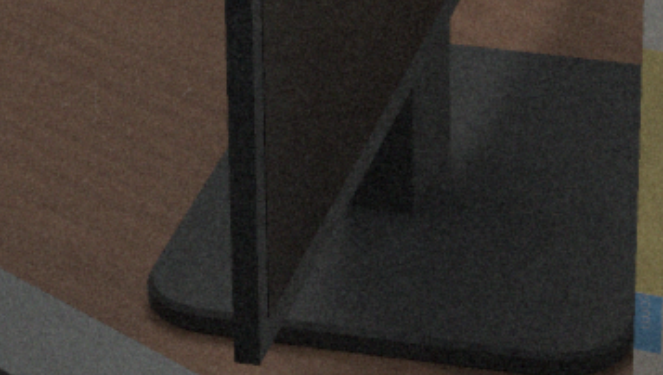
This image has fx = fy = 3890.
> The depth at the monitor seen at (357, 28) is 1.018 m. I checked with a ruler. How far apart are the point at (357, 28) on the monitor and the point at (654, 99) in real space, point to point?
0.08 m.
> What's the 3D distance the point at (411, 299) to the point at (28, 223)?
0.129 m.
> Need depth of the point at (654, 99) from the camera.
1.003 m.
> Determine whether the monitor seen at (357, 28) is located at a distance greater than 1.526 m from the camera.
Nope.
